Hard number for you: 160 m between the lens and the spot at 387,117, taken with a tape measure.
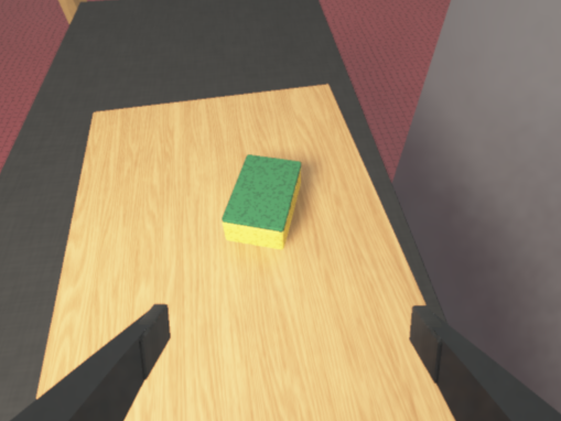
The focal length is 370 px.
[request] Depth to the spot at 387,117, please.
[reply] 160 m can't be right. It looks like about 1.705 m.
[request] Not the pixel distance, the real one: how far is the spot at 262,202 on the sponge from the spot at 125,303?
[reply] 0.179 m
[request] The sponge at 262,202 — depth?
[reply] 0.411 m
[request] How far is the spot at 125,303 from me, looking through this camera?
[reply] 0.379 m
